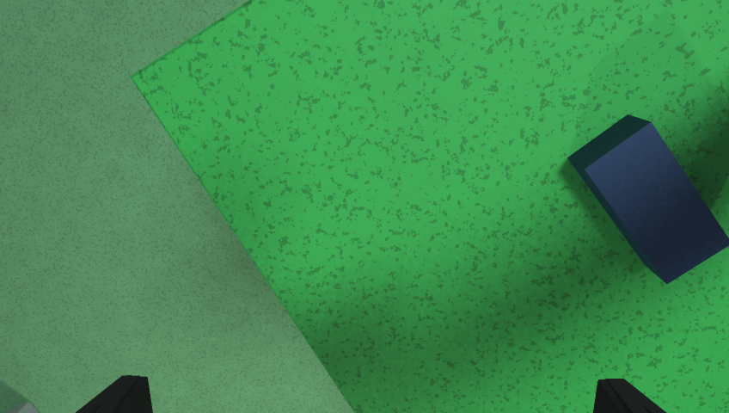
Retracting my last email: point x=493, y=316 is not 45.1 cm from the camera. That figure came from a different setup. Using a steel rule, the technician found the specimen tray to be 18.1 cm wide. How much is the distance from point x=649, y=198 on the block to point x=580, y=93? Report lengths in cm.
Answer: 7.6
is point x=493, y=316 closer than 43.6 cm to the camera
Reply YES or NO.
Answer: YES
